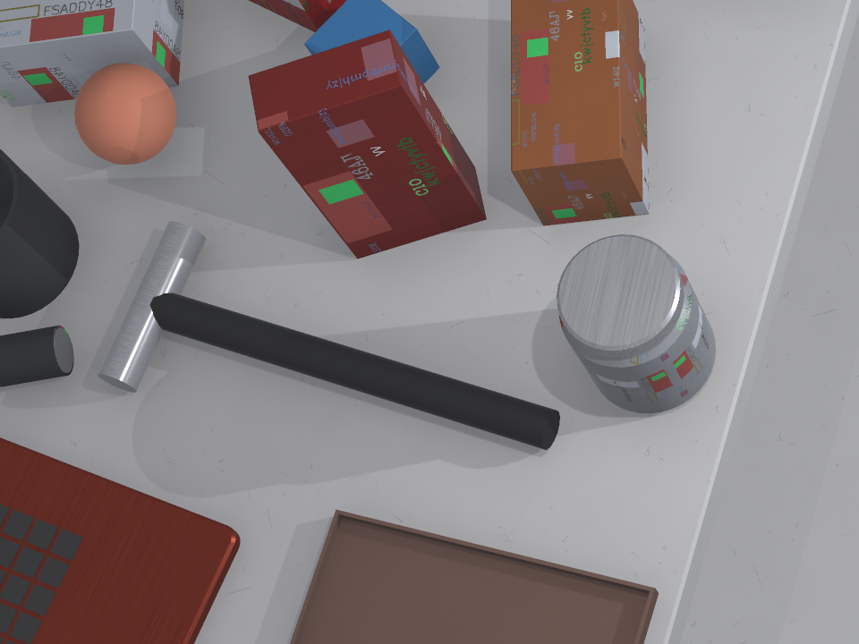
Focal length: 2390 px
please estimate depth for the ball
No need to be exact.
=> Along the camera's viewing axis, the ball is 1.5 metres out.
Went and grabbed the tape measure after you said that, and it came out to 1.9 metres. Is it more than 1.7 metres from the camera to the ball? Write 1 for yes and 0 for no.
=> 1
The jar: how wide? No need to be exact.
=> Measured across, the jar comes to 0.1 metres.
